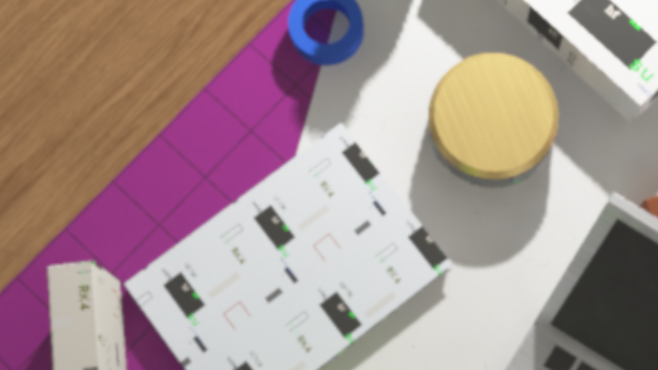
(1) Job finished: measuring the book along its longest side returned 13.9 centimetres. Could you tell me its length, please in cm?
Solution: 13.9 cm
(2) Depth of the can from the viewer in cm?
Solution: 73.7 cm
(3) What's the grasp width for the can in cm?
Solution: 6.6 cm
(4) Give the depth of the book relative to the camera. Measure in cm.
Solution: 73.2 cm
